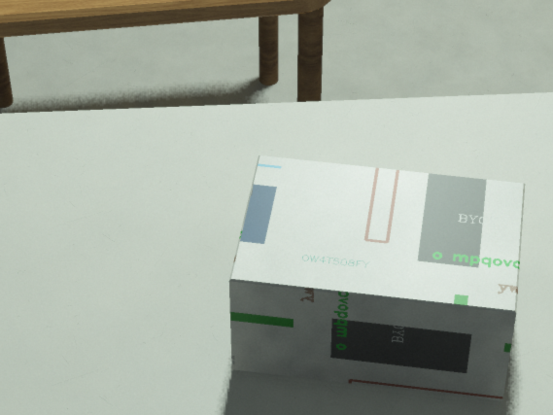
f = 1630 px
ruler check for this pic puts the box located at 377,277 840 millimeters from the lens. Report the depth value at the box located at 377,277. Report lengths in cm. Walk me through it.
Distance = 84.0 cm (given)
Answer: 84.0 cm
